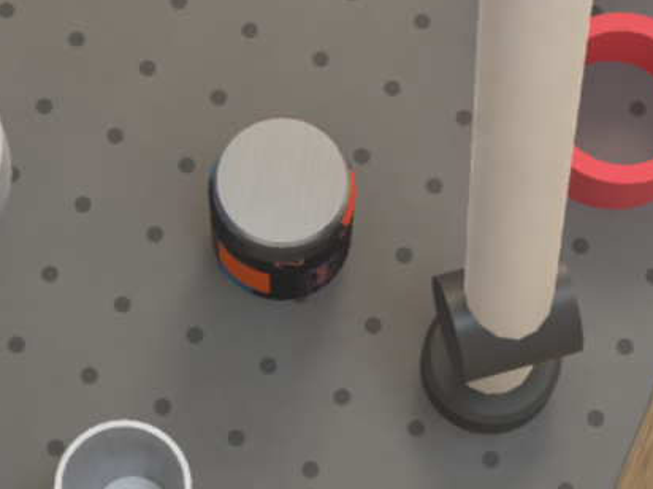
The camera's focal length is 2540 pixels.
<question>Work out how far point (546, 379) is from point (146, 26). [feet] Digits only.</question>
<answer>1</answer>
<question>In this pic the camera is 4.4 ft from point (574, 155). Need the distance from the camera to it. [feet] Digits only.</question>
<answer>4.4</answer>
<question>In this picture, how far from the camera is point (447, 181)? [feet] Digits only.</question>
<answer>4.5</answer>
